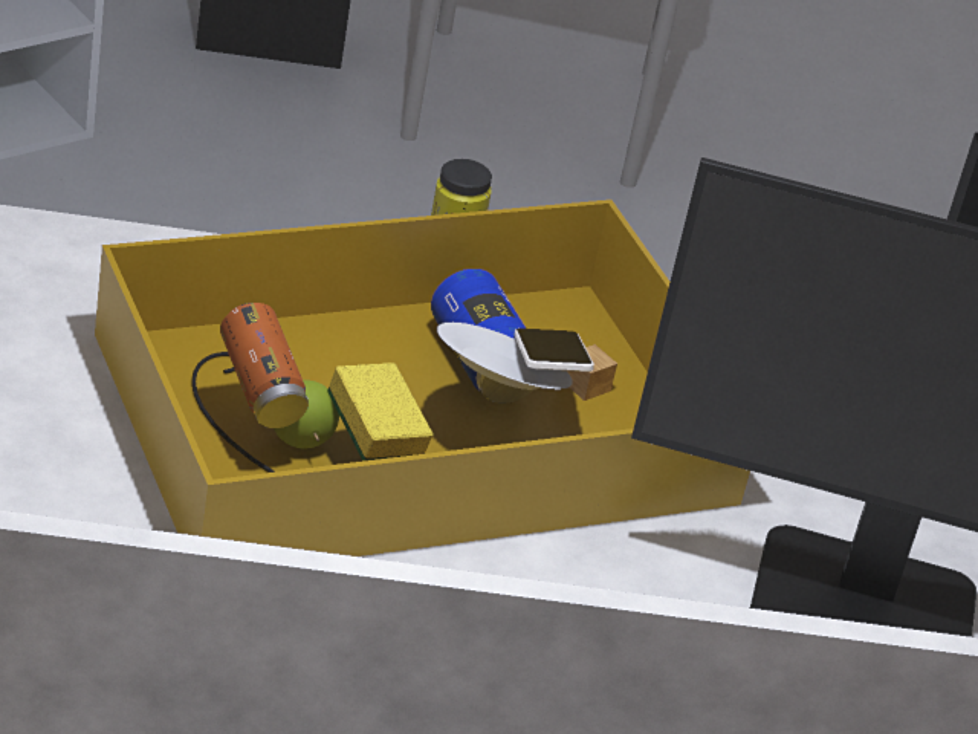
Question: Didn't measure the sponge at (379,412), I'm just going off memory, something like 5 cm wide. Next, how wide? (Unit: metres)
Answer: 0.08 metres.

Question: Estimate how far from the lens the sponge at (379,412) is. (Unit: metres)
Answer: 2.61 metres.

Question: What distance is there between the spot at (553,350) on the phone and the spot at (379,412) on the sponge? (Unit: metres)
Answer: 0.2 metres.

